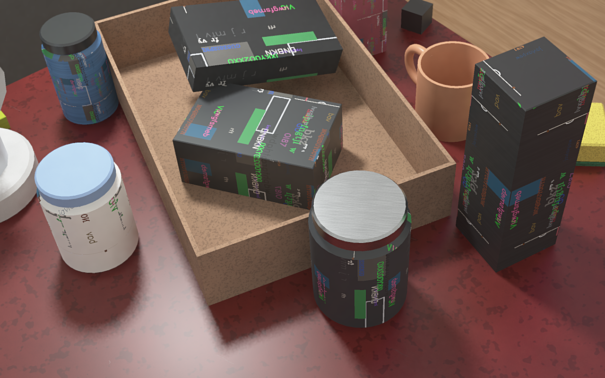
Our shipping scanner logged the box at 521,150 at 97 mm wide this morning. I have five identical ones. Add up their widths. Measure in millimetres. 485 mm
